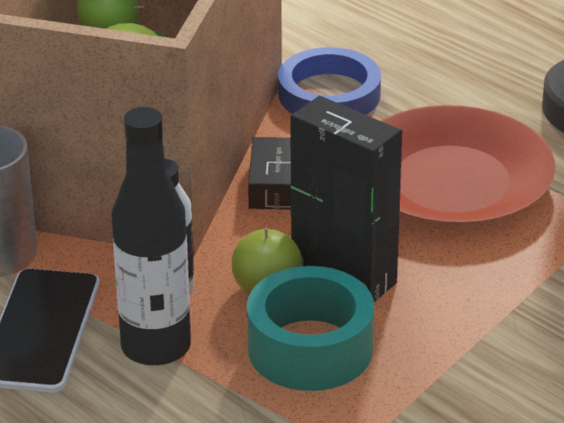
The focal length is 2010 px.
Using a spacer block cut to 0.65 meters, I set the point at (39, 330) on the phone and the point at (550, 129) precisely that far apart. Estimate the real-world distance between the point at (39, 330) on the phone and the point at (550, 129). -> 0.65 meters
